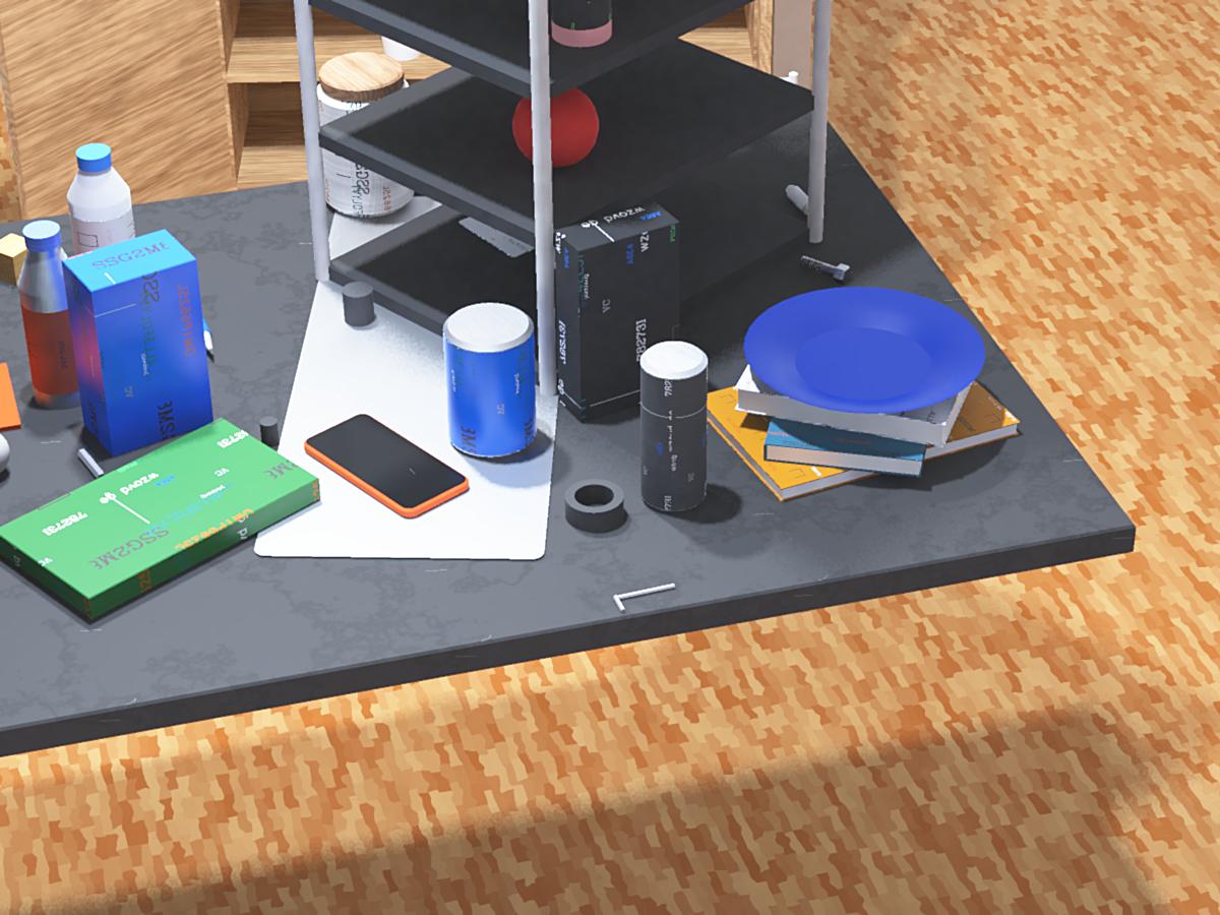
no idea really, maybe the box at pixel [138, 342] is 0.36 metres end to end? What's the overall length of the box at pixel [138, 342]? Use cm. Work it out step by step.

Distance from the camera ≈ 232.1 cm
Endpoints: (126, 241), (153, 442)
Span in pixels = √((153 − 126)² + (442 − 241)²) = 203 px
Focal length ≈ 2800 px
Physical span = distance from the camera × span in pixels ÷ focal length = 232.1 × 203 ÷ 2800 = 16.8 cm
